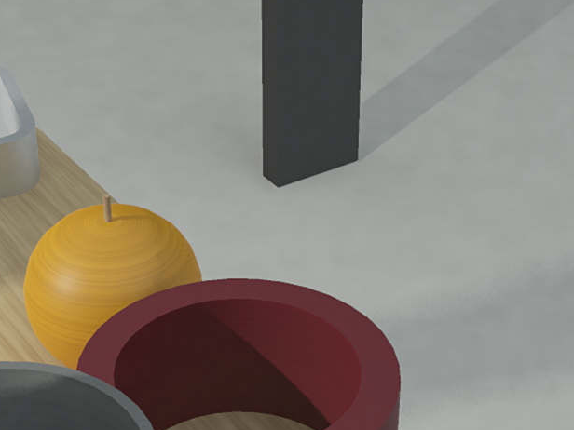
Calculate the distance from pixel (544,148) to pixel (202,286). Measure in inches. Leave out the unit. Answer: 72.6
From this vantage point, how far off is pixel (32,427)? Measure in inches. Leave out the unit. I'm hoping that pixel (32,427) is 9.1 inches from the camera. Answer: 14.9
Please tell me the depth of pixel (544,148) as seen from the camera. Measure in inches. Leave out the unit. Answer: 90.1
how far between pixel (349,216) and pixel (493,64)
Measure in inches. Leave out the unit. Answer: 21.3
